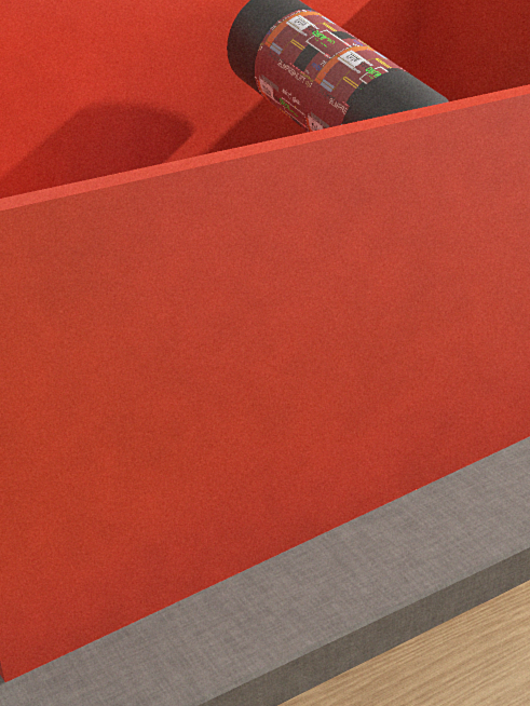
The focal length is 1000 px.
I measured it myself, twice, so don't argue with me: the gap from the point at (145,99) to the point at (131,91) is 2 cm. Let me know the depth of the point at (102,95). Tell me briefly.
110.3 cm from the camera.
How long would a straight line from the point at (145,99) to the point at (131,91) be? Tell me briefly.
2 cm, going by the figure you gave.
